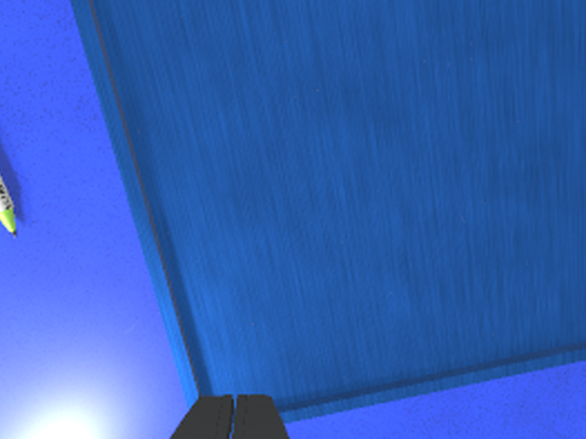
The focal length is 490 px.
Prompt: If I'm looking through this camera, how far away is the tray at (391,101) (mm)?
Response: 256 mm

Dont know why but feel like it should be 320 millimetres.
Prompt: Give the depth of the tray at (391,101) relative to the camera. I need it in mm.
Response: 256 mm

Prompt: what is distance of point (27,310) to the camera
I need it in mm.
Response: 260 mm

